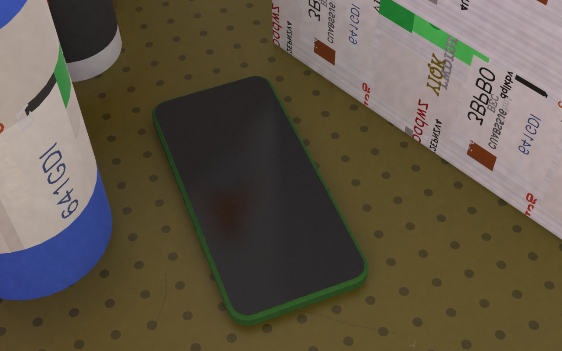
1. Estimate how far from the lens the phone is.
Roughly 391 millimeters
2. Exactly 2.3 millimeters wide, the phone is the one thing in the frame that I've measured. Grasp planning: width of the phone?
2.3 millimeters can't be right. It looks like about 68 millimeters.
